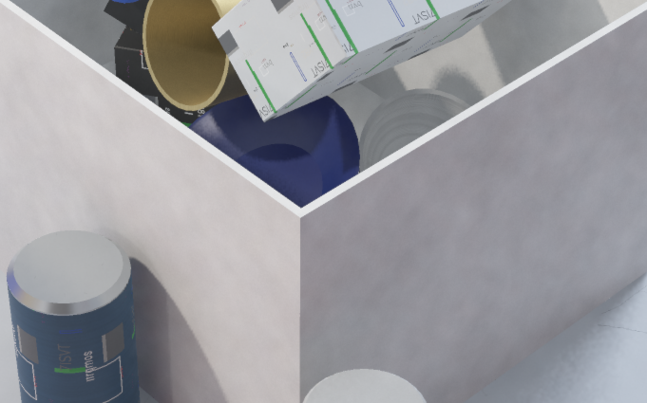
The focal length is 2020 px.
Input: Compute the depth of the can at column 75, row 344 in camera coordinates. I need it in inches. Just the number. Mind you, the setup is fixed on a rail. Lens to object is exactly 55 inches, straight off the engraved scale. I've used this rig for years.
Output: 55
